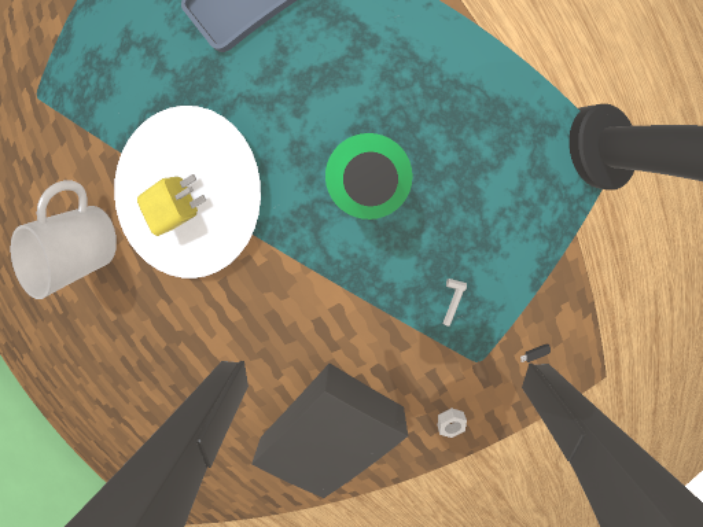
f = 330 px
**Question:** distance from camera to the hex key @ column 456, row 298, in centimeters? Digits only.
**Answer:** 31

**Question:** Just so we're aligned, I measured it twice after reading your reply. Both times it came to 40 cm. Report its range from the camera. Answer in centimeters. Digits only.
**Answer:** 40

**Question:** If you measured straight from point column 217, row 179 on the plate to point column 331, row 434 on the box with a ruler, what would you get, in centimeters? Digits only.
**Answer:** 36

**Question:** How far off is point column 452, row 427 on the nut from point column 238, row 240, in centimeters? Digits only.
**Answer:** 42

